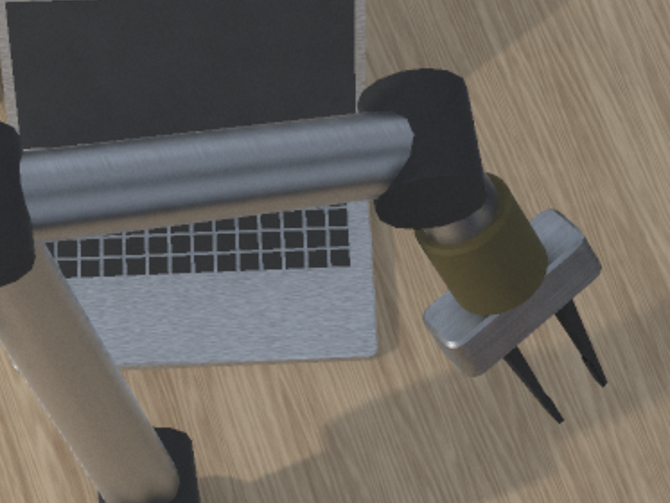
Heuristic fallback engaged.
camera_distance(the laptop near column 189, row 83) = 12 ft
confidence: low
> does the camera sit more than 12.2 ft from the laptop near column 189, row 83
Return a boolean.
False
